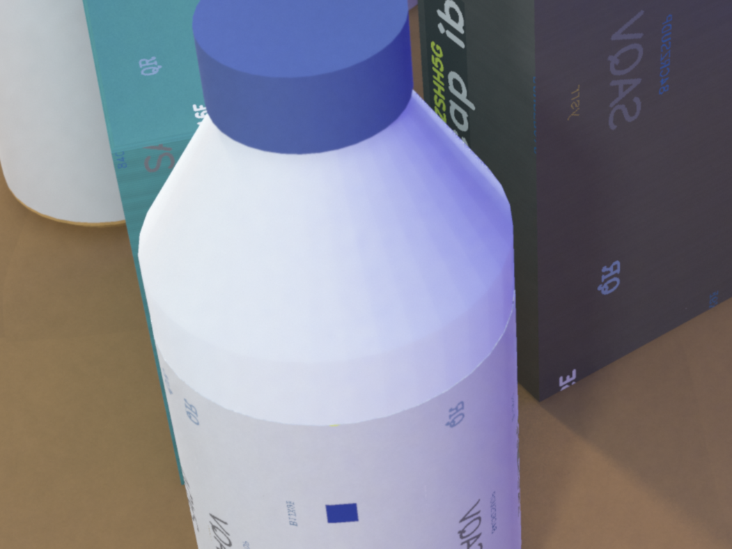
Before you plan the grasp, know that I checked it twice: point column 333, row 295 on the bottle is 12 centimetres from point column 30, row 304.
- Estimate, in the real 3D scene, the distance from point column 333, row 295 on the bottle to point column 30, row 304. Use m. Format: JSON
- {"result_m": 0.12}
